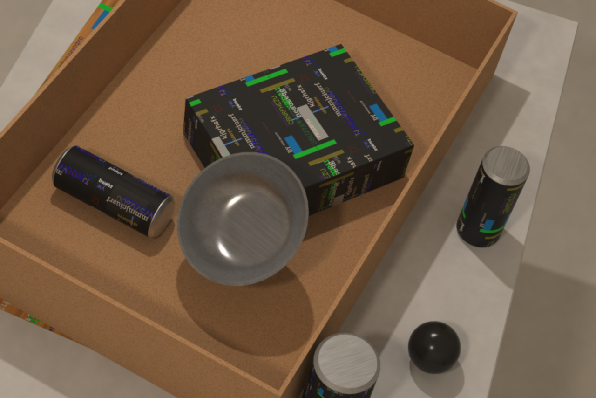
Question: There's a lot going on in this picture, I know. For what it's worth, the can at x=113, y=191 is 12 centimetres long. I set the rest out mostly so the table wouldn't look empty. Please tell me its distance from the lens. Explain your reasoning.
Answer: Actual span ≈ 12.0 cm, as given
Endpoints: (57, 161), (169, 221)
Apparent span = √((169 - 57)² + (221 - 161)²) = 127 px
Focal length ≈ 1260 px
Depth = focal length × actual span / apparent span = 1260 × 12.0 / 127 = 119.1 cm
